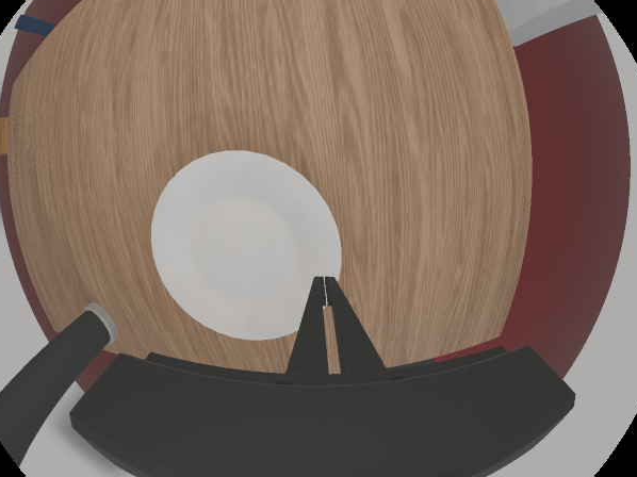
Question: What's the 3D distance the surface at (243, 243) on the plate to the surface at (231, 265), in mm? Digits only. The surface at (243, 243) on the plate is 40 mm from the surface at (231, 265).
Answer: 40

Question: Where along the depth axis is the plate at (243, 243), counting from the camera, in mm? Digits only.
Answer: 300

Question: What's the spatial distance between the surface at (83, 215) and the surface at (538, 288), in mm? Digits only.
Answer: 2959

